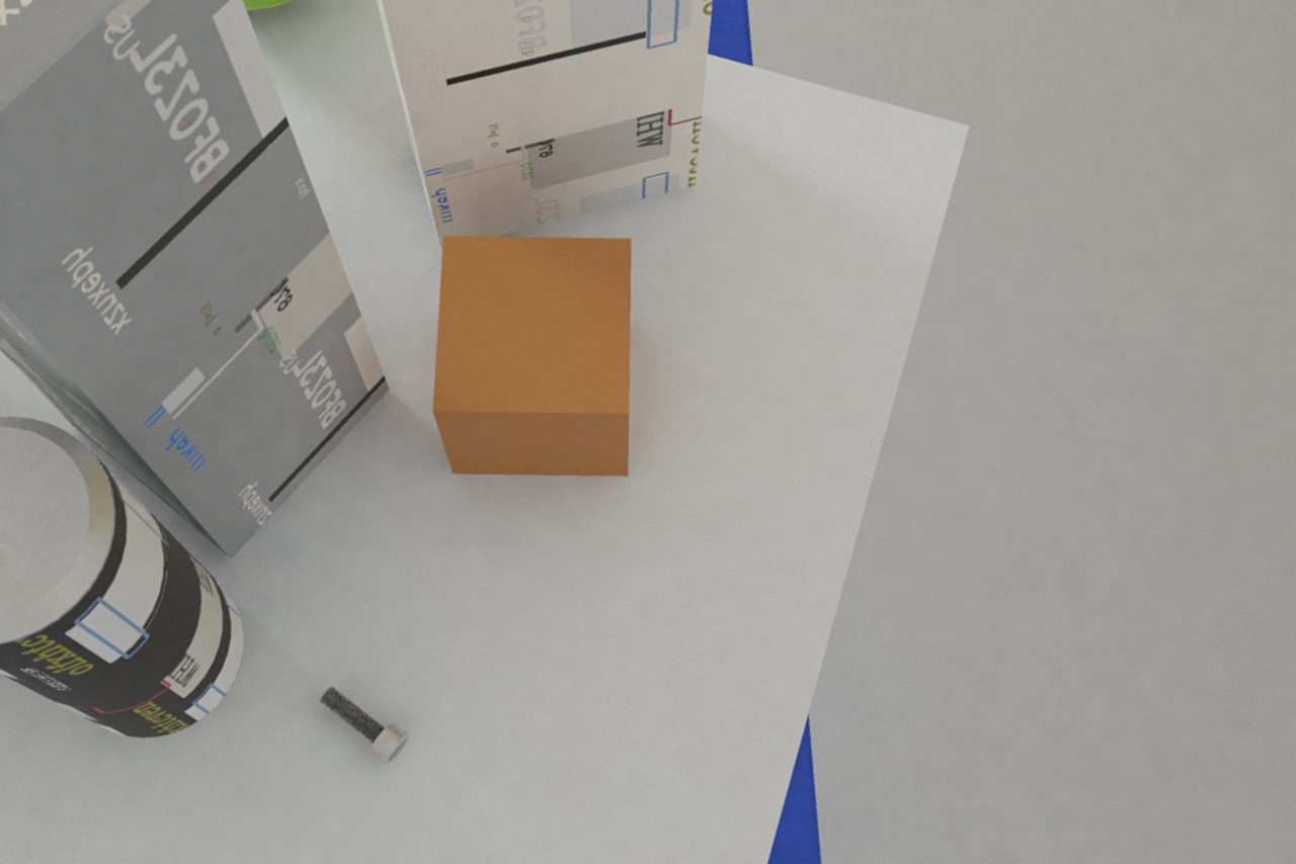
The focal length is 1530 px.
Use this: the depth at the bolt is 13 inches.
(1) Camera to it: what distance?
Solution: 13 inches
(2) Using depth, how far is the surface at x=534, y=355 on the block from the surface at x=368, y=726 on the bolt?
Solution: approx. 3.5 inches
